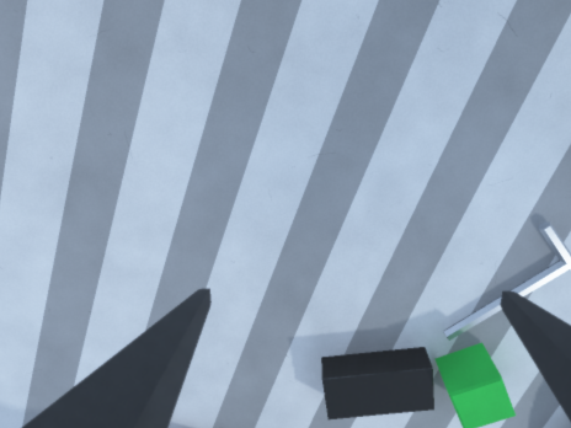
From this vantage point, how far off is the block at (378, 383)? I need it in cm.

The camera is 22.4 centimetres from the block at (378, 383).

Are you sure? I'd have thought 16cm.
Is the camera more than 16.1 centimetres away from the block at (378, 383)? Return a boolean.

true

